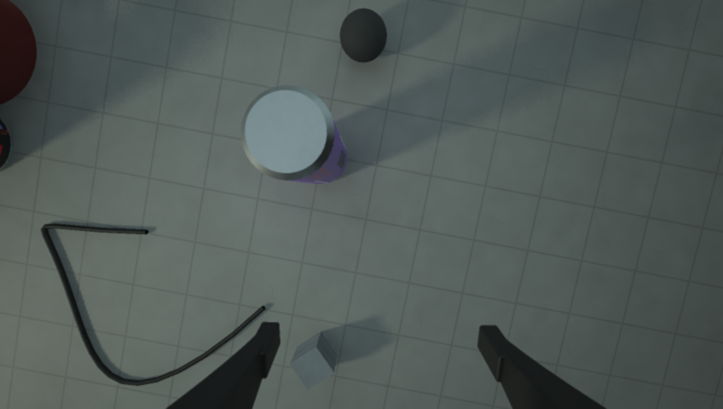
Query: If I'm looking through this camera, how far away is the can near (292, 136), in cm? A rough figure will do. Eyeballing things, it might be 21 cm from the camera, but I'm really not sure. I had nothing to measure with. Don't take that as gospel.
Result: 16
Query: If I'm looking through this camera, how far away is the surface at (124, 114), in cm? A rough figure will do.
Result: 29
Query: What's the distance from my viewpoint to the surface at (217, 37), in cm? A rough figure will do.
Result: 29
